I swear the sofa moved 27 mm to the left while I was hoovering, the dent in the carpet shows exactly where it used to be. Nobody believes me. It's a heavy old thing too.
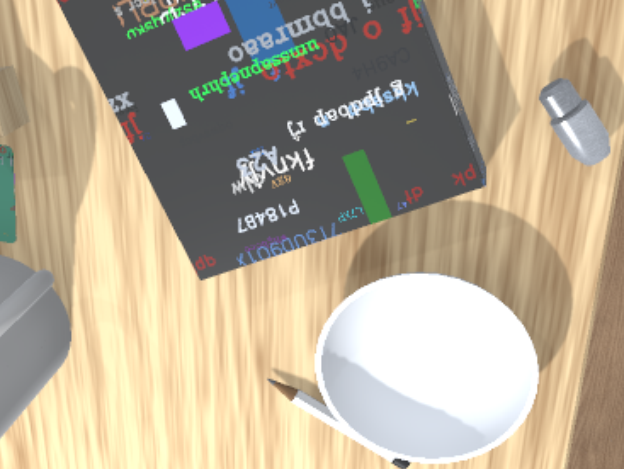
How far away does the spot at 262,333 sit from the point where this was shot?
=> 447 mm, roughly.
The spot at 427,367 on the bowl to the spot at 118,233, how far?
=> They're about 171 mm apart.
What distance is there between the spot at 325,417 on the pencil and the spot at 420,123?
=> ~173 mm
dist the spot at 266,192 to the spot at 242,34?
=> Roughly 71 mm.
